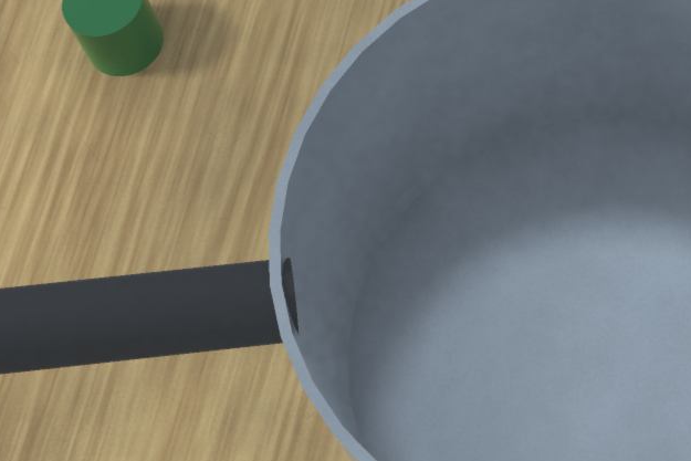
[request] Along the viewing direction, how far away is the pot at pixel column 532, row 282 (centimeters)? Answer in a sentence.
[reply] The depth is 50.2 centimetres.
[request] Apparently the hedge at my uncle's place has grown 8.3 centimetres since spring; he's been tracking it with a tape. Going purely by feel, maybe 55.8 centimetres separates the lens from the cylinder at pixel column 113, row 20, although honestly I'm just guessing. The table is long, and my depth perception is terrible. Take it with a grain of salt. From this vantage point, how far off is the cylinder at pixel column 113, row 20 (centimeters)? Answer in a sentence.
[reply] It's about 54.1 centimetres away.
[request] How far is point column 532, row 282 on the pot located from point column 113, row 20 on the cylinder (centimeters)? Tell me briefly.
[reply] About 16.4 centimetres.
